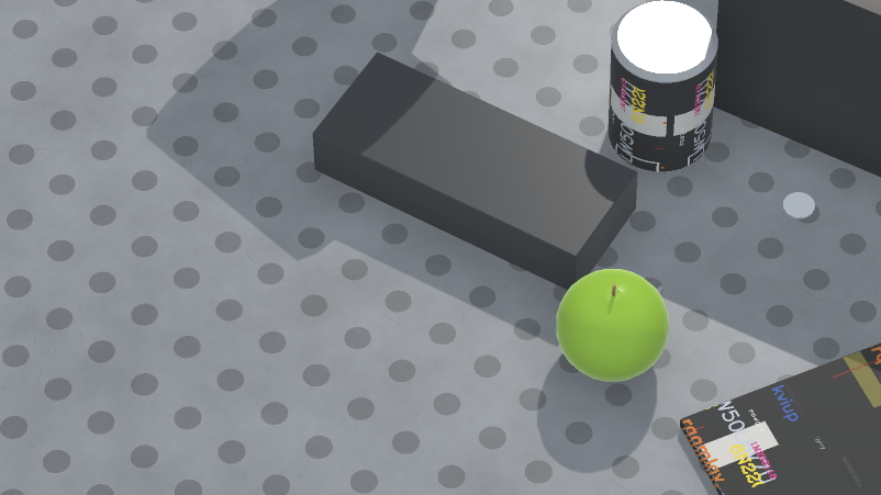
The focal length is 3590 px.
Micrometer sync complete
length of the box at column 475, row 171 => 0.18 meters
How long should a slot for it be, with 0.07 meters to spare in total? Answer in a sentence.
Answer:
That comes to 0.25 meters.
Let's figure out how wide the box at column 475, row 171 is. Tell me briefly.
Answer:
0.08 meters
